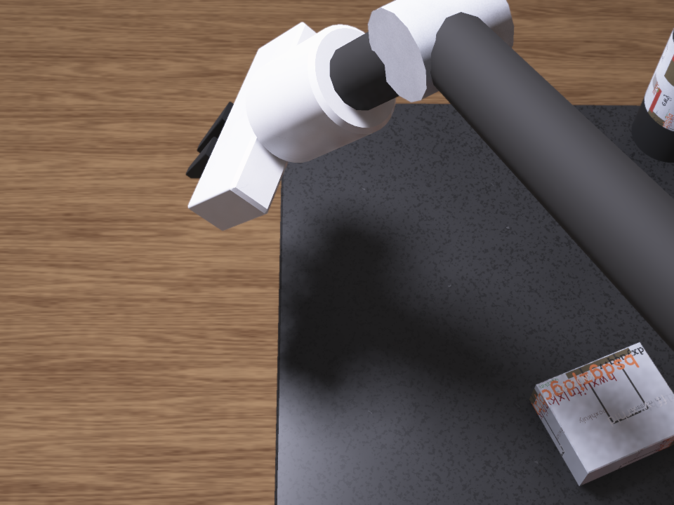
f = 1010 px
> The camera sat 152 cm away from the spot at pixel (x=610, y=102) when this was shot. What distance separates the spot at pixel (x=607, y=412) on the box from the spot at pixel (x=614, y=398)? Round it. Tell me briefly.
1 cm
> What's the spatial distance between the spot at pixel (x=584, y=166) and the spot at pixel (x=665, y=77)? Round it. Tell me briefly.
31 cm
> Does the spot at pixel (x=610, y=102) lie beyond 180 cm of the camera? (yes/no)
no
